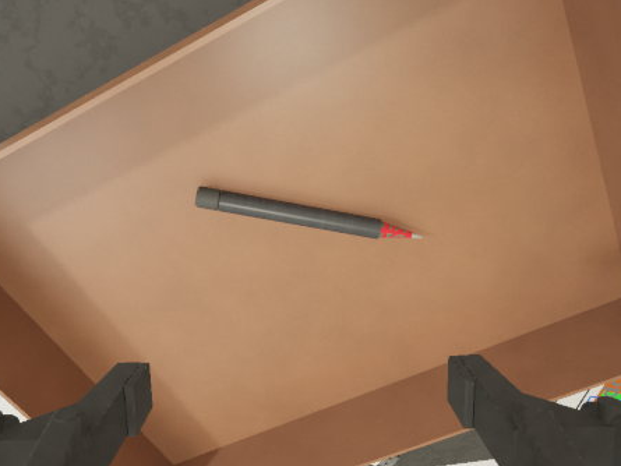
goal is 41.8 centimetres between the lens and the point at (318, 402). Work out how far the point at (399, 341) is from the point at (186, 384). about 13.4 centimetres
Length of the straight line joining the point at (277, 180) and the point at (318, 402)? about 15.6 centimetres
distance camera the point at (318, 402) about 33 centimetres
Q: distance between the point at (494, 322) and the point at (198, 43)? about 22.8 centimetres
